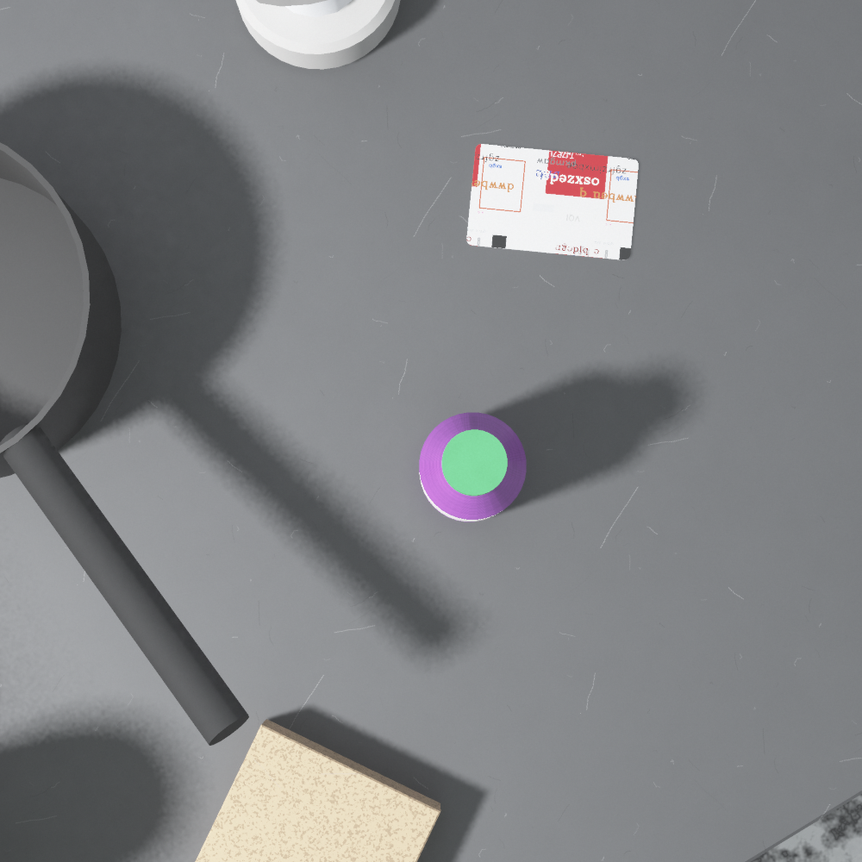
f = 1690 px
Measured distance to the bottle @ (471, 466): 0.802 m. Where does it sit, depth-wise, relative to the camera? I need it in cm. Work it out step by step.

Distance from the camera ≈ 80.2 cm (from the question)
No estimate is needed, so the answer is 80.2 cm.
